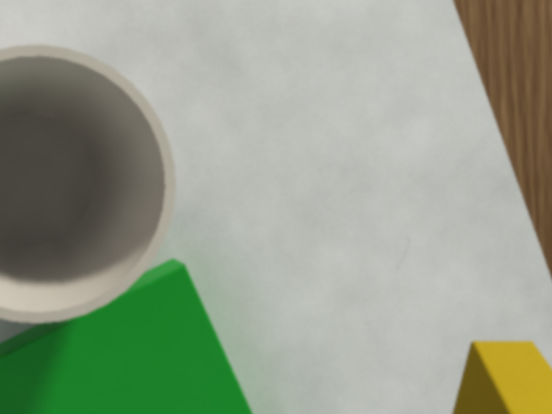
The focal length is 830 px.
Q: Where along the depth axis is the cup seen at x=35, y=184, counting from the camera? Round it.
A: 29cm
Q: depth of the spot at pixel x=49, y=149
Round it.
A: 29cm
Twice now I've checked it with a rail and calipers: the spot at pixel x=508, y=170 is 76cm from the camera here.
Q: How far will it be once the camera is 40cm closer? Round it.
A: 36cm
